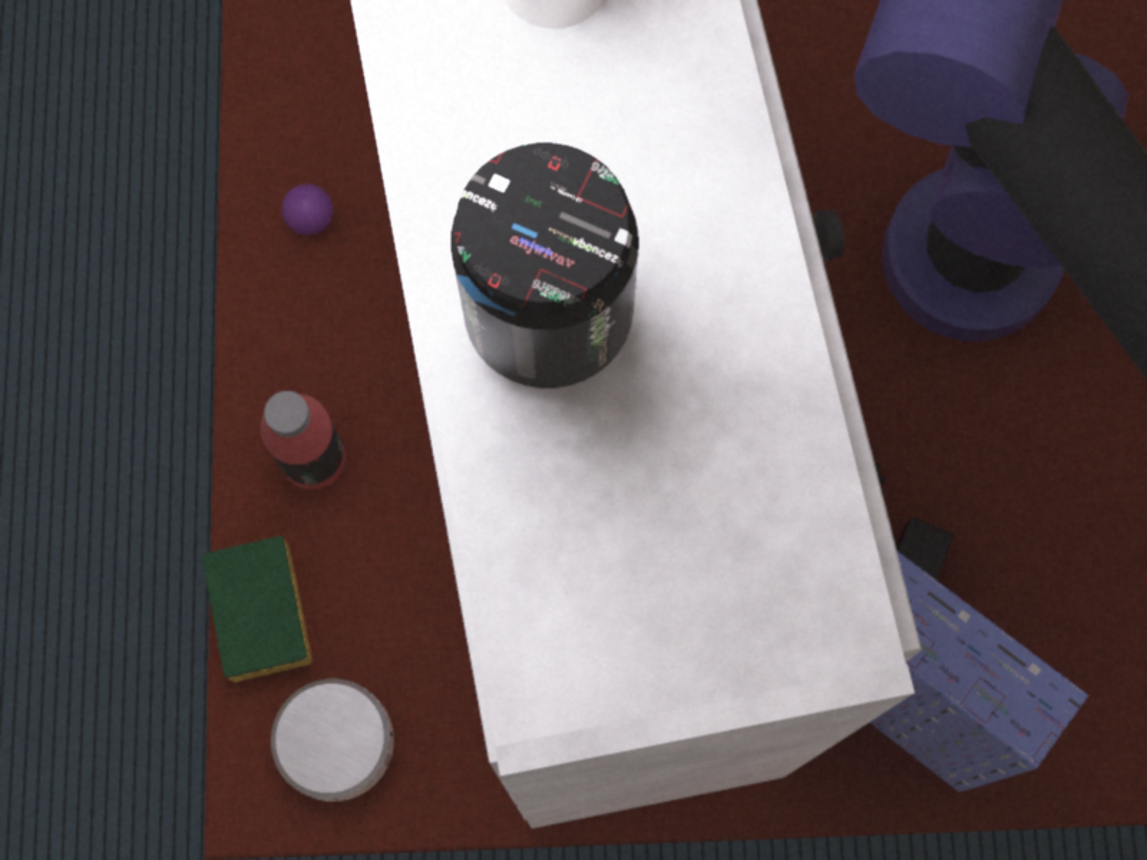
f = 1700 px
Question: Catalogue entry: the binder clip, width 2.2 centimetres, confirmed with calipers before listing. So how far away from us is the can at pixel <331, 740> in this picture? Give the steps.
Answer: Actual size ≈ 8.7 cm
Opposite edges: (271, 740), (393, 740)
Size in pixels = 393 - 271 = 122 px
Depth = focal length × actual size / size in pixels = 1700 × 8.7 / 122 = 121.2 cm
